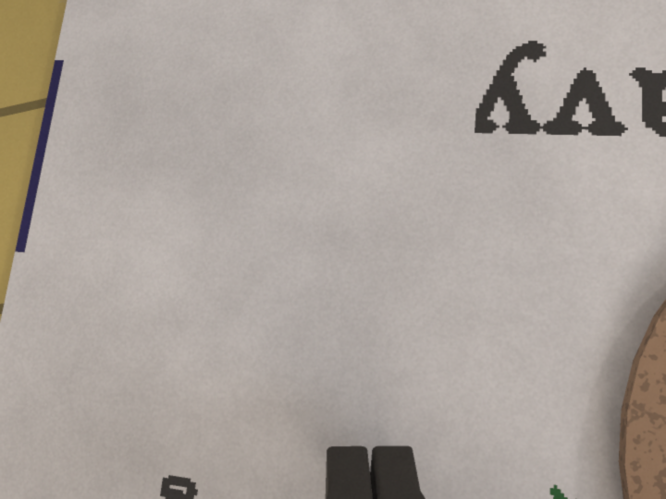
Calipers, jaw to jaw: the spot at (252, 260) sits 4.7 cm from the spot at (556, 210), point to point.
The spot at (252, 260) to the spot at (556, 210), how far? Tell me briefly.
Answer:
Using the given value, 4.7 cm.
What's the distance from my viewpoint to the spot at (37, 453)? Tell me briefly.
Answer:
The camera is 9.5 cm from the spot at (37, 453).
